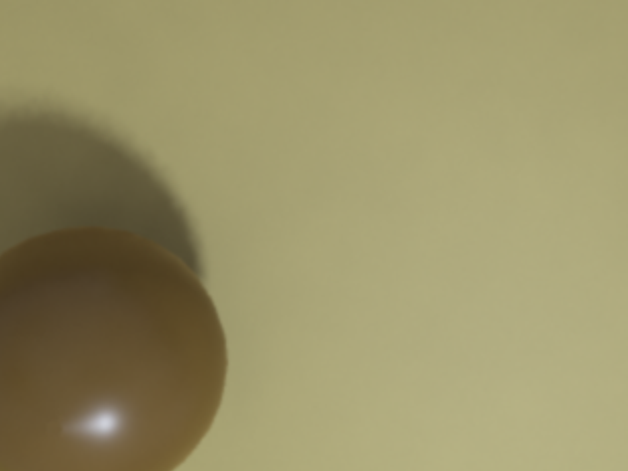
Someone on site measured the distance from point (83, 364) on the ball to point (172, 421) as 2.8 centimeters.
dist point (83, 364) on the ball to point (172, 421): 2.8 centimeters
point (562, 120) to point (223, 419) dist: 14.2 centimeters
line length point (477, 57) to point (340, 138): 4.6 centimeters
